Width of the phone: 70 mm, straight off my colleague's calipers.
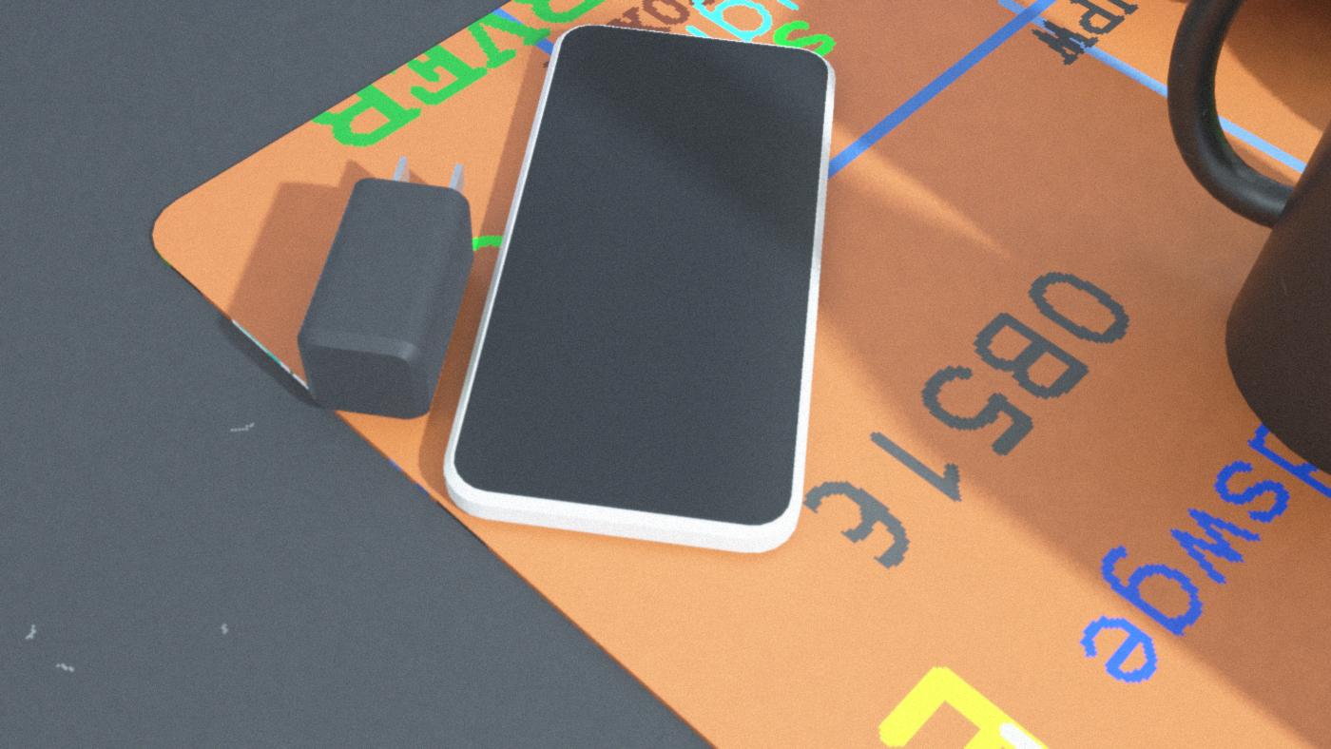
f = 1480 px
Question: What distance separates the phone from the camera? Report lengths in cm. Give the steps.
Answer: True span = 7.0 cm (your figure)
Edge pixels: (497, 264), (816, 306)
Span in the image = sqrt((816 - 497)**2 + (306 - 264)**2) = 322 px
Distance = focal length * true span / span in the image = 1480 * 7.0 / 322 = 32.2 cm
